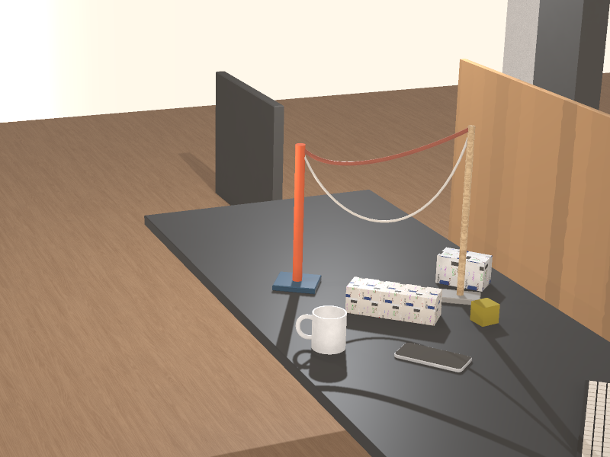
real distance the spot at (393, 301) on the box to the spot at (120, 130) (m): 4.2
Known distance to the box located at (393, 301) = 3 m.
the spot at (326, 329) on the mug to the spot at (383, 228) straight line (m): 0.9
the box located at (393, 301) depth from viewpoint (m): 3
